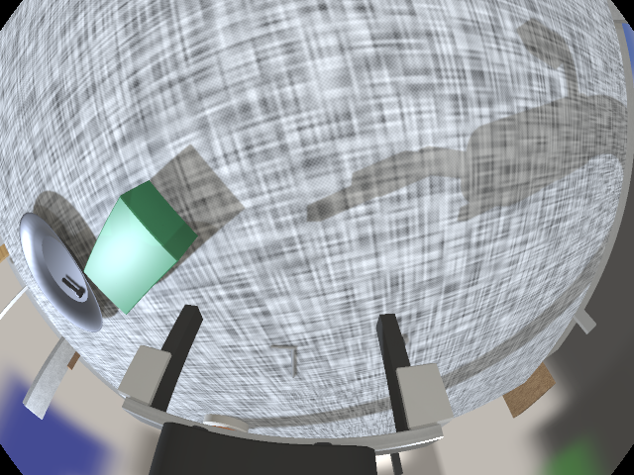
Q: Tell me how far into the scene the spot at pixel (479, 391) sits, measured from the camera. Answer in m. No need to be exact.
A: 0.35 m
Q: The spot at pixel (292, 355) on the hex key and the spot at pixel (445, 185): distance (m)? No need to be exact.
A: 0.2 m
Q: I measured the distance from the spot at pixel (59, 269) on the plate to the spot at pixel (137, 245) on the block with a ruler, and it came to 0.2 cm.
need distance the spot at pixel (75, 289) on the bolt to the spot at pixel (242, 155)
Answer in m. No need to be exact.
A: 0.26 m
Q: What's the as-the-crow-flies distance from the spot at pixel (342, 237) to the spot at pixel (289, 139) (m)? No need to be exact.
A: 0.07 m
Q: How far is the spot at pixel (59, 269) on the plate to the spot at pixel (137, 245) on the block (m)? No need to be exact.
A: It looks closer to 0.2 m, so I'd double-check that 0.2 cm.
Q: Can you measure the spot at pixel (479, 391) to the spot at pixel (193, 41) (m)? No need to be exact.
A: 0.67 m
